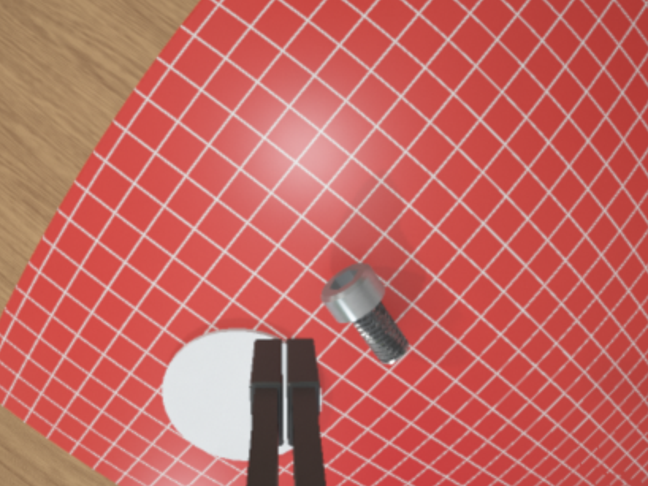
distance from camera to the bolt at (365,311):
0.234m
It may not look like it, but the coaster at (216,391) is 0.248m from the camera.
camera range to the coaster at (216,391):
0.248m
